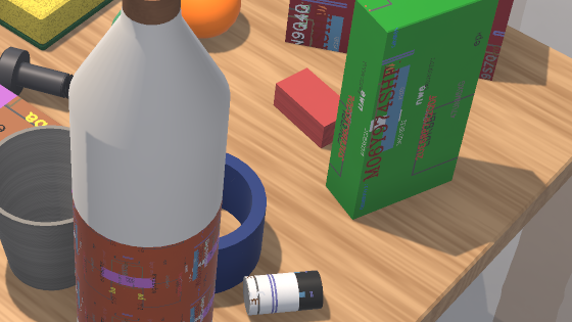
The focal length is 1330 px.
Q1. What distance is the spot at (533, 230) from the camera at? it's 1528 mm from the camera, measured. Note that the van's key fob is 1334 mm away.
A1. 1528 mm

